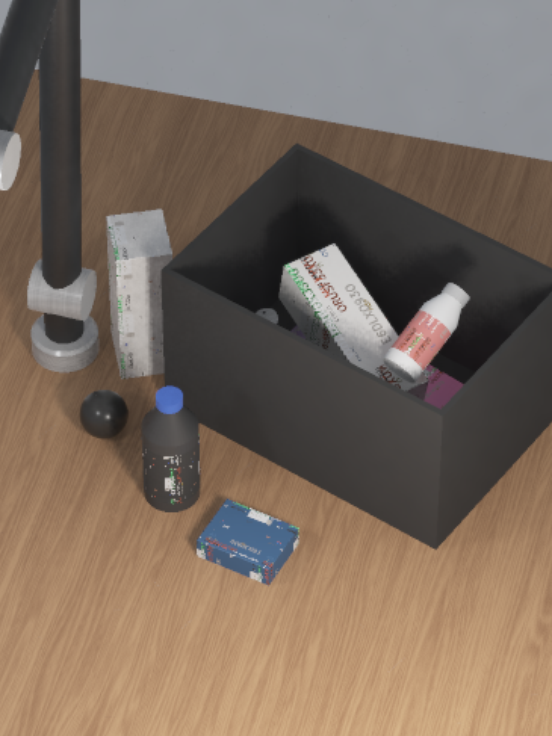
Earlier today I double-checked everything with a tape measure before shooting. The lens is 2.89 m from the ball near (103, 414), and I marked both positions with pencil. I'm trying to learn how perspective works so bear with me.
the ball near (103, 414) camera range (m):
2.89
